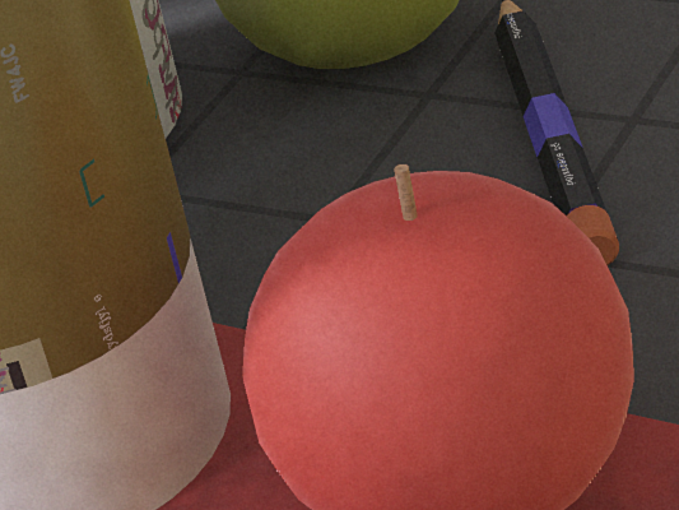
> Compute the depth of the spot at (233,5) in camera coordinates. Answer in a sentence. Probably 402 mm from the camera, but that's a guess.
The camera is separated from the spot at (233,5) by 556 mm.
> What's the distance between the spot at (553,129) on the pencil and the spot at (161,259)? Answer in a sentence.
The direct distance between the spot at (553,129) on the pencil and the spot at (161,259) works out to 121 mm.
